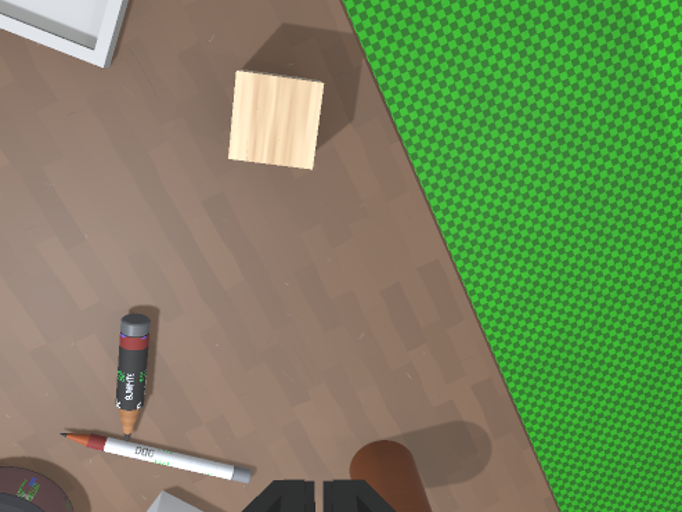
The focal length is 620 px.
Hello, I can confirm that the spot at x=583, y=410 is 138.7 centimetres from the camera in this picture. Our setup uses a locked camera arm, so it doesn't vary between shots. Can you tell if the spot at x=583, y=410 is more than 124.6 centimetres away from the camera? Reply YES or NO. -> YES
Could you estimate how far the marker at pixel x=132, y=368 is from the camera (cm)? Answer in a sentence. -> The depth is 44.7 centimetres.
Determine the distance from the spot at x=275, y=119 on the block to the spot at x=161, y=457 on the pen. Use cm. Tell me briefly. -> Straight line: 28.3 centimetres.
